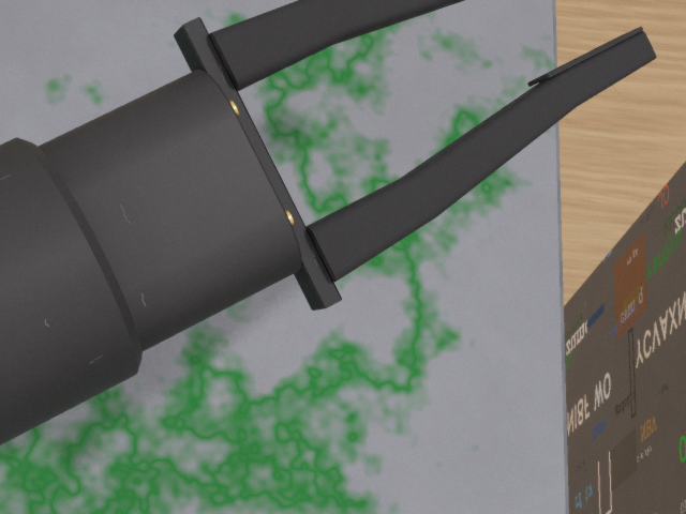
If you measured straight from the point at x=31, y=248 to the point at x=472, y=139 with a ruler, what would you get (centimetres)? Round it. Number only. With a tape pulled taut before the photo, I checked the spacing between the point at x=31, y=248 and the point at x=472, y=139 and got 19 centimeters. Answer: 19
